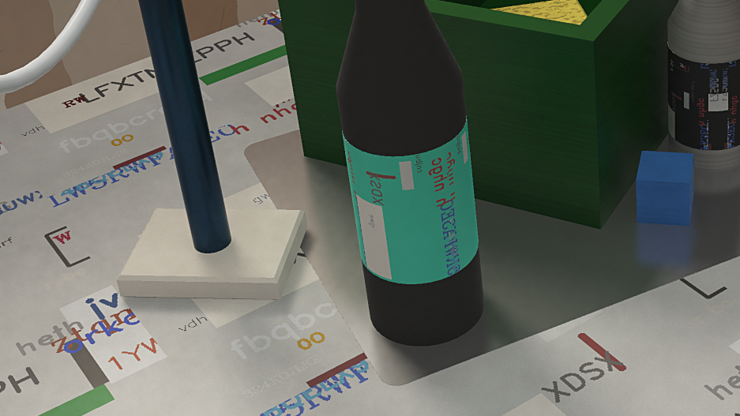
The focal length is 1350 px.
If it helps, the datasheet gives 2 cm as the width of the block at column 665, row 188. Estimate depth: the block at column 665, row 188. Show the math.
Real size = 2.0 cm (given)
Endpoints: (636, 186), (693, 189)
Size in the image = √((693 − 636)² + (189 − 186)²) = 57 px
Depth = focal length × real size / size in the image = 1350 × 2.0 / 57 = 47.4 cm
